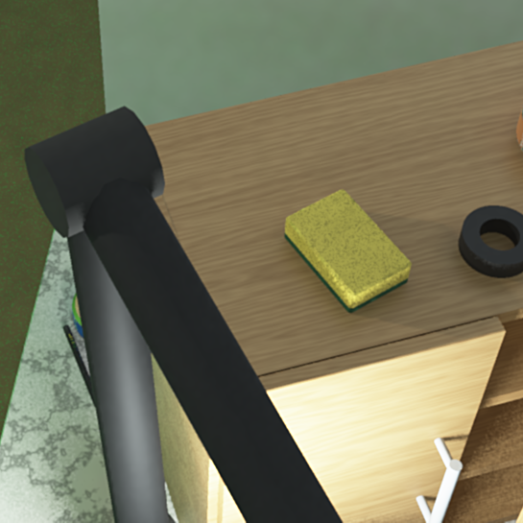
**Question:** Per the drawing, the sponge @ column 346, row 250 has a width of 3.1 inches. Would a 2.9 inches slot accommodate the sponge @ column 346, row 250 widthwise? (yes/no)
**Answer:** No

